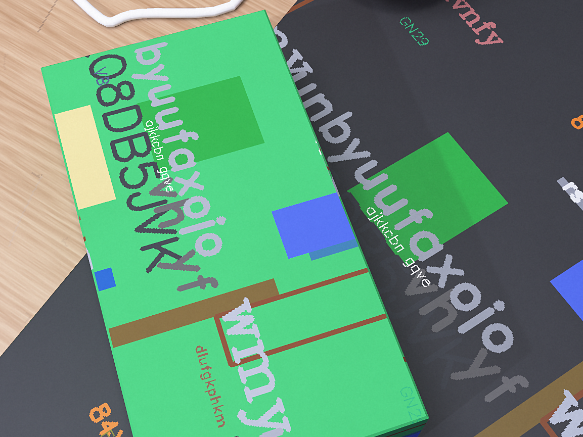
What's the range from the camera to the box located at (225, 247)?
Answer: 30.1 centimetres
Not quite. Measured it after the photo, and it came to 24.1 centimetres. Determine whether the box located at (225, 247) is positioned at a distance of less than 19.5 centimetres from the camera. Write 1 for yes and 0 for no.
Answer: 0
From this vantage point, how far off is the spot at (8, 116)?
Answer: 29.7 centimetres
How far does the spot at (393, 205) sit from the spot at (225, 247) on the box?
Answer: 6.8 centimetres
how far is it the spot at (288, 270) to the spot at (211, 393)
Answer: 3.9 centimetres
